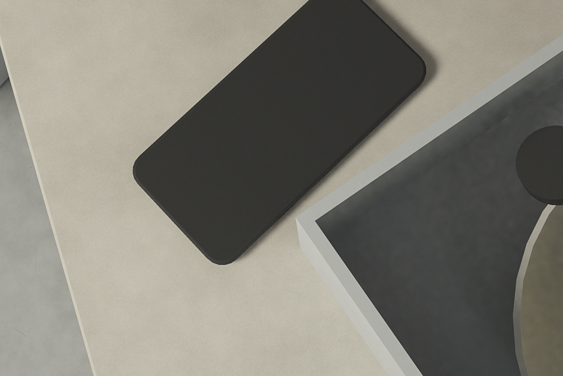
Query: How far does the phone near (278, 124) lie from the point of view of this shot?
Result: around 45.6 centimetres
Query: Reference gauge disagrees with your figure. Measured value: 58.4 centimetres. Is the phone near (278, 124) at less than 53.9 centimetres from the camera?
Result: no
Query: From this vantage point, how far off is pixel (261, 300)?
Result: around 57.5 centimetres
